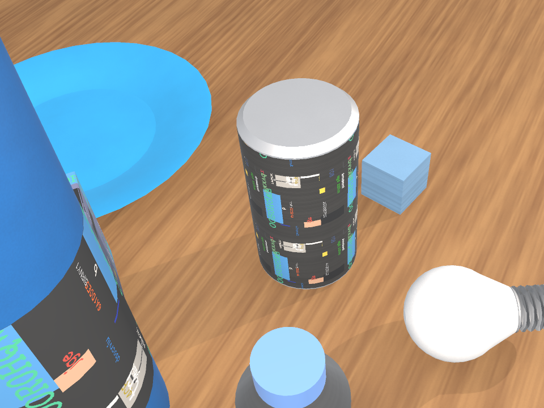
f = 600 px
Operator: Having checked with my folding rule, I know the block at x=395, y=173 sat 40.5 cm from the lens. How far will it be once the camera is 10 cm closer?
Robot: 30.5 cm
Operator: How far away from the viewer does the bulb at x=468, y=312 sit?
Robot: 31 cm
